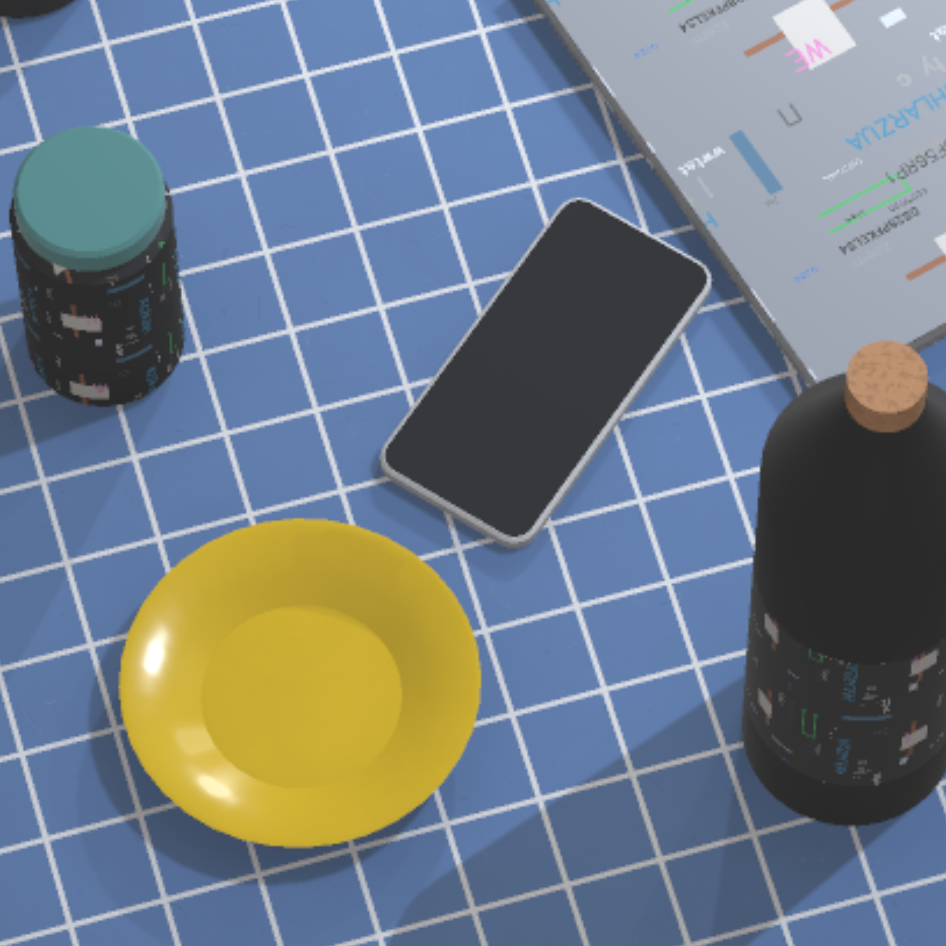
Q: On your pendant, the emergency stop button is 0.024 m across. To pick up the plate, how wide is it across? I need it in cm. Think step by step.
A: Distance ≈ 267.7 cm
Endpoints: (119, 683), (479, 683)
Size in the image = 479 − 119 = 360 px
Focal length ≈ 6560 px
Physical size = distance × size in the image ÷ focal length = 267.7 × 360 ÷ 6560 = 14.7 cm
